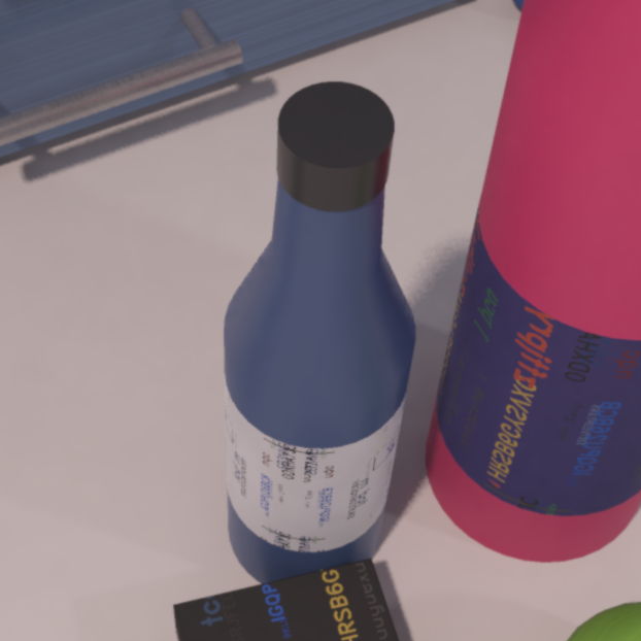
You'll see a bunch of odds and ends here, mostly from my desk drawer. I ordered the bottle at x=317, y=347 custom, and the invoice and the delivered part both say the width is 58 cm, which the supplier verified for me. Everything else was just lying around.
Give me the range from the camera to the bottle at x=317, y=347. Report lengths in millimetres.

402 millimeters

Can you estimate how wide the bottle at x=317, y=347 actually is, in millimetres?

Roughly 58 millimeters. The 58 cm figure must have the wrong number or unit.

